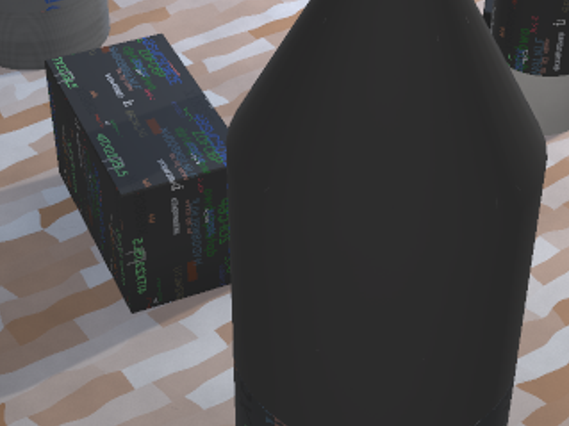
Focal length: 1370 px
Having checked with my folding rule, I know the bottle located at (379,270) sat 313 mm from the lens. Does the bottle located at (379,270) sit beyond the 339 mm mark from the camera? no
